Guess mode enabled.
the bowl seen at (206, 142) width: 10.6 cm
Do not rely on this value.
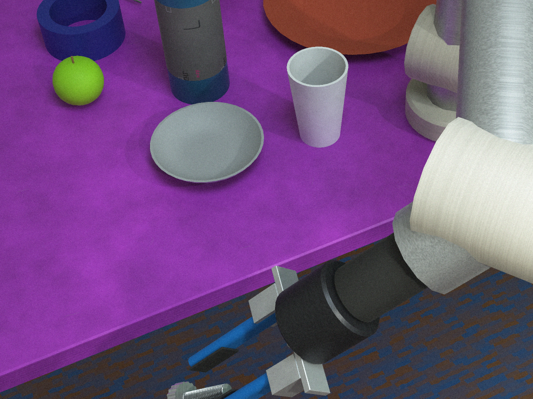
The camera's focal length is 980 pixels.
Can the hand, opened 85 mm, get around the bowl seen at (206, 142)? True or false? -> False
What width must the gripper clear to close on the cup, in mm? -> Around 61 mm
